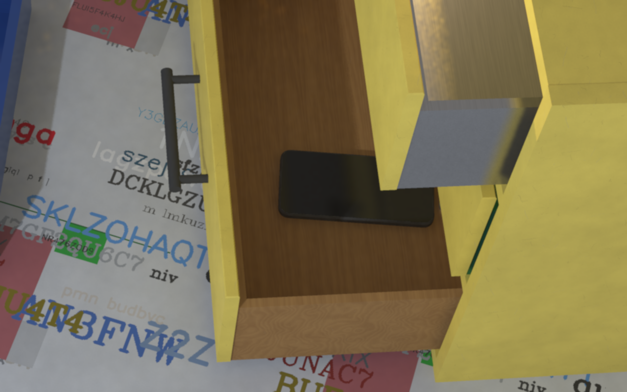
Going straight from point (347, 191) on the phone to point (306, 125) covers 0.08 meters.
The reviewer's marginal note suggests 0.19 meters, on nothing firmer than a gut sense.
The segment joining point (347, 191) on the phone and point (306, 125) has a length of 0.08 meters.
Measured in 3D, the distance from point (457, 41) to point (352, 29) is 0.38 meters.
